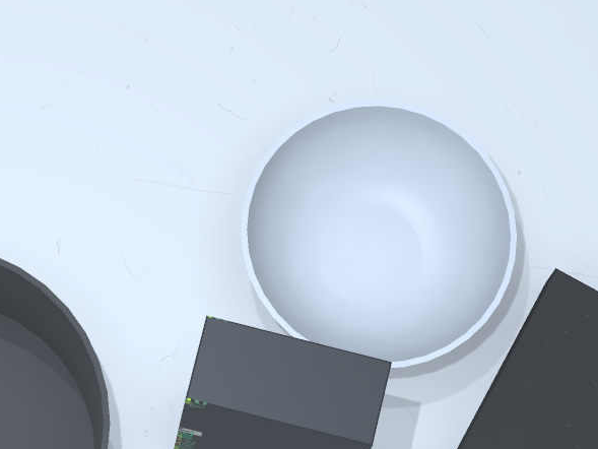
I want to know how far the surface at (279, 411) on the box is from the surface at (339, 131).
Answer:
0.22 m.
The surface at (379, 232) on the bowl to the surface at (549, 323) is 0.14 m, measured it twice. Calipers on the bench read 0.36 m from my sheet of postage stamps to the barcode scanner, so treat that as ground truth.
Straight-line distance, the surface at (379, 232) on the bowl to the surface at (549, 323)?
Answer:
0.14 m.
